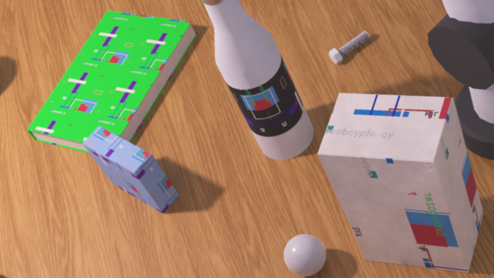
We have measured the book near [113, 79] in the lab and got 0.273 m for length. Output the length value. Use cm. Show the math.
Real size ≈ 27.3 cm (from the question)
So the length is 27.3 cm.
